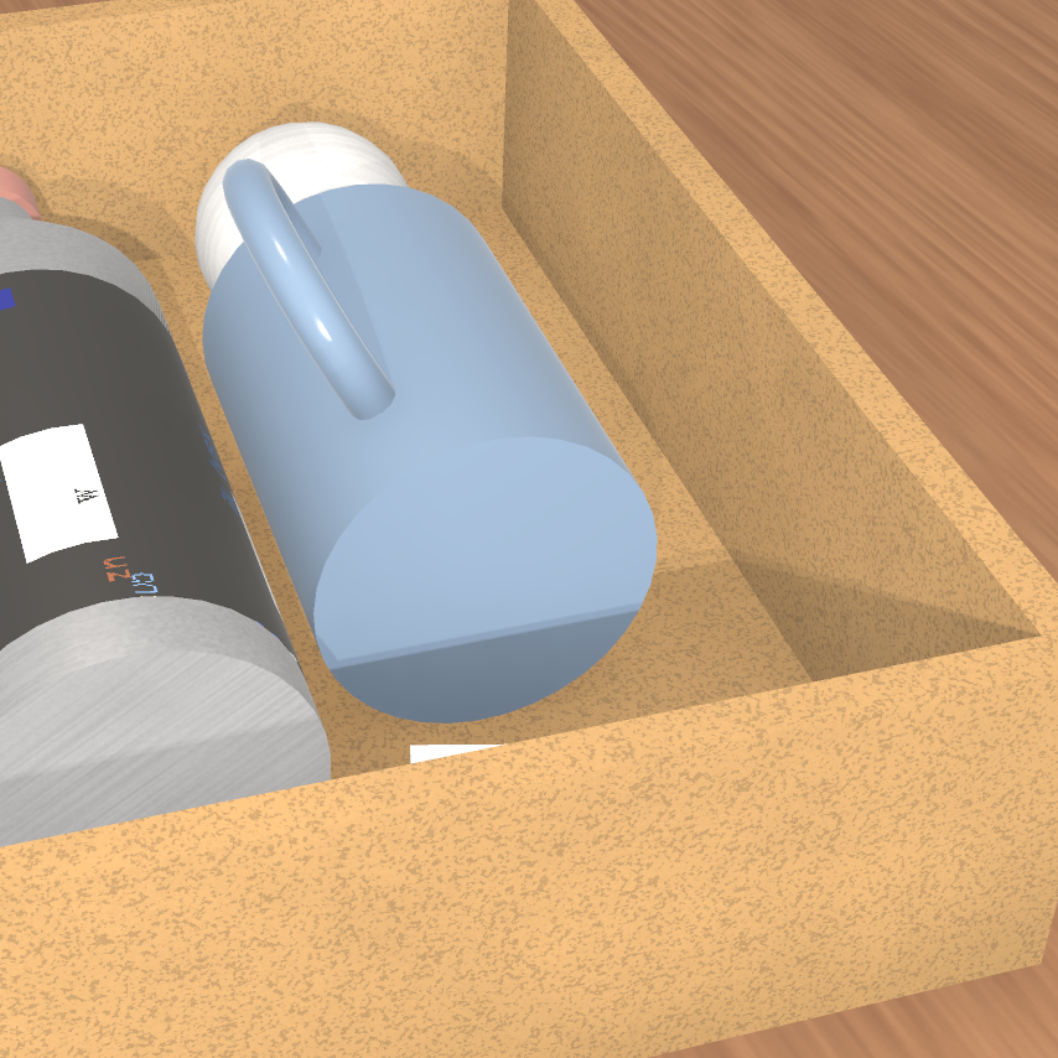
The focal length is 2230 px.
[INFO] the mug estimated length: 12.3 cm
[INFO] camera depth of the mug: 42.1 cm
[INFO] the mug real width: 6.9 cm
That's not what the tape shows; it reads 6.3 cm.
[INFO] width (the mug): 6.3 cm
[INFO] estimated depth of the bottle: 36.6 cm
